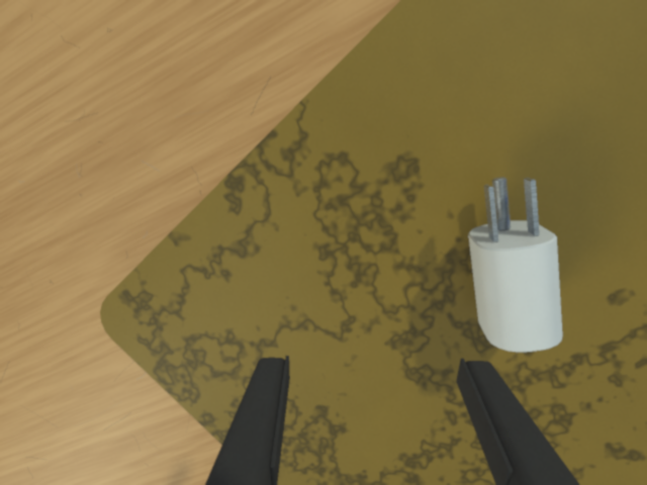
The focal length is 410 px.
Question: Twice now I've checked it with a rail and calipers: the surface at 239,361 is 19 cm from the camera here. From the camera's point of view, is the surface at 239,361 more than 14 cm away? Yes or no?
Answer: yes

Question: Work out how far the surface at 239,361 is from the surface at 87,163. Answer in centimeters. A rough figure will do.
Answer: 11

